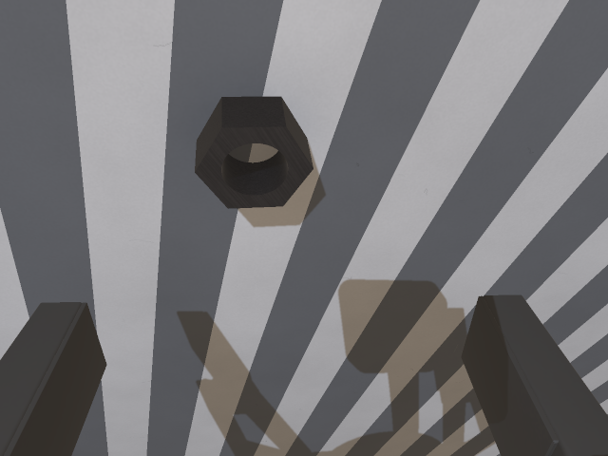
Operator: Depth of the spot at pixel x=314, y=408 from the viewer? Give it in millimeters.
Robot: Around 263 mm
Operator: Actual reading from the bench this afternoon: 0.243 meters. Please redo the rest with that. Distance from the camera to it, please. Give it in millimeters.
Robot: 243 mm
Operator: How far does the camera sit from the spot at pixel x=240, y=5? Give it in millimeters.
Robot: Around 94 mm
